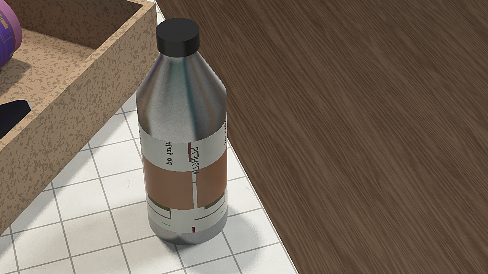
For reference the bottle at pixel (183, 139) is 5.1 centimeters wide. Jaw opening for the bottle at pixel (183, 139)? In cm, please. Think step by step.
Real span ≈ 5.1 cm (given)
Answer: 5.1 cm
